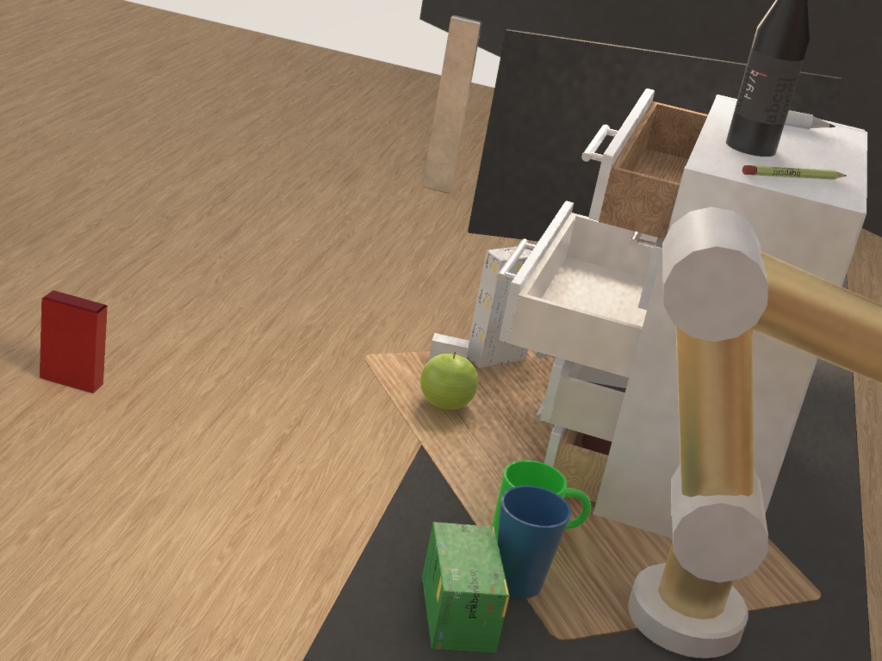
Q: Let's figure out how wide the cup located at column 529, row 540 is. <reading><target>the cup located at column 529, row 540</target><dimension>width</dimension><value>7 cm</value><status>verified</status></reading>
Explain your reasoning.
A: True size ≈ 7.0 cm (your figure)
So the width is 7.0 cm.
